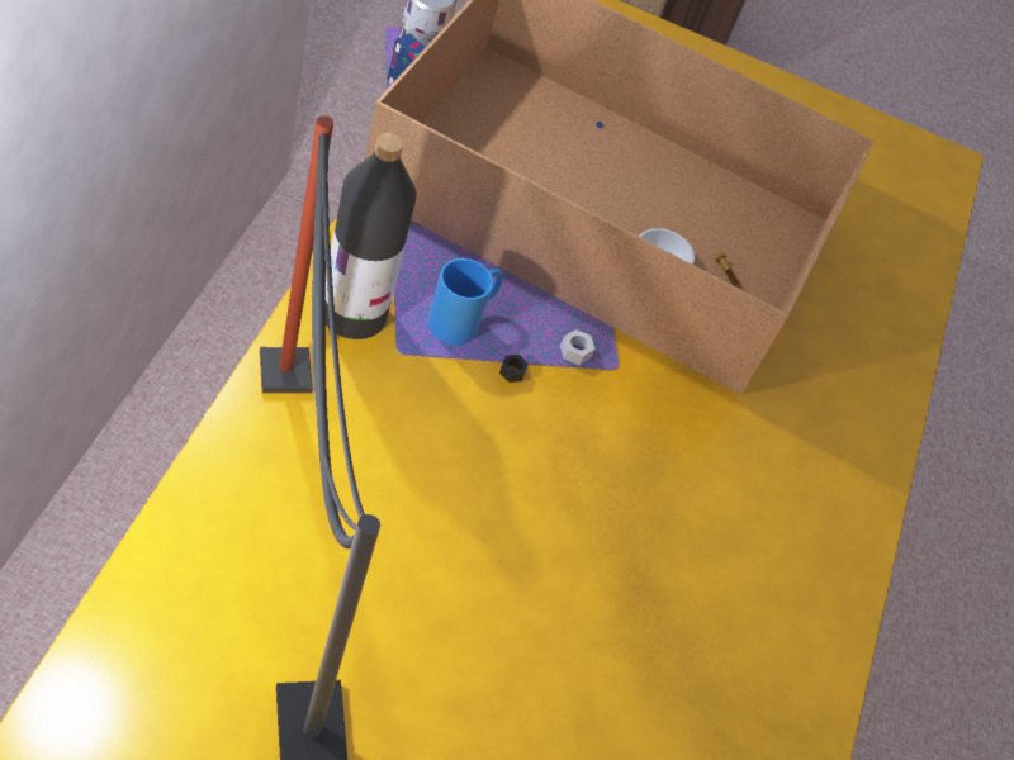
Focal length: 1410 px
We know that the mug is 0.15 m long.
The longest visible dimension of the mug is 0.15 m.
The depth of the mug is 2.36 m.
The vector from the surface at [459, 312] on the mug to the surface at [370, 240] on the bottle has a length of 0.24 m.
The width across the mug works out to 0.09 m.
